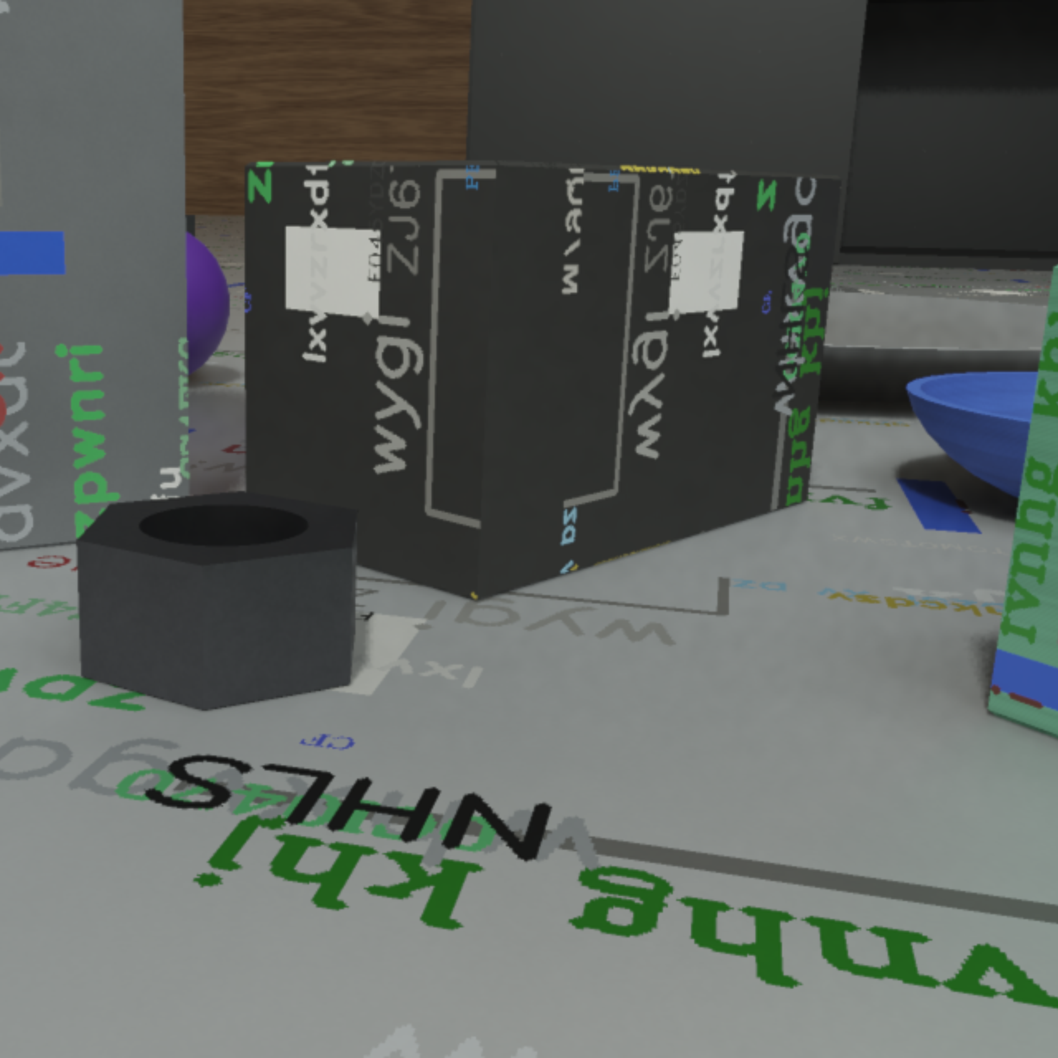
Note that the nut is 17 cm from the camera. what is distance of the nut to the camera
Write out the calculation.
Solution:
Depth ~ 17.0 cm (as stated)
There's nothing to calculate: the depth is 17.0 cm.
